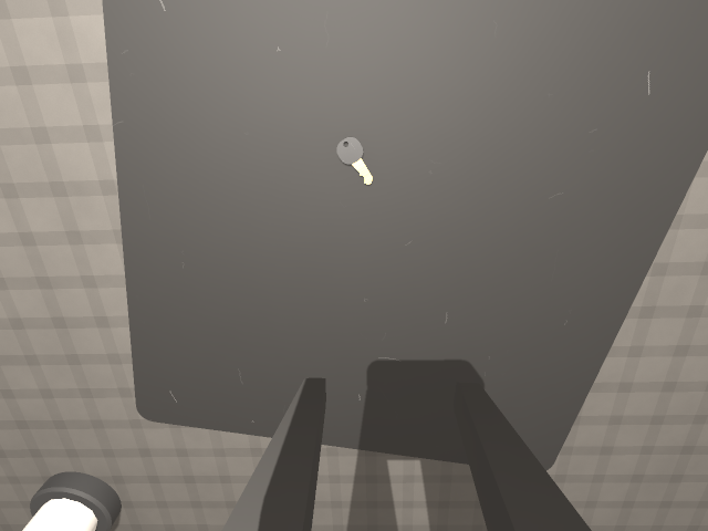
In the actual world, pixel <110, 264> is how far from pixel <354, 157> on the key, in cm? 23.1 cm.
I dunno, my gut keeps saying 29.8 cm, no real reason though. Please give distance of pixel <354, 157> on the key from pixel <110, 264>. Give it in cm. 23.1 cm.
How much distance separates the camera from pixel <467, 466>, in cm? 40.6 cm.
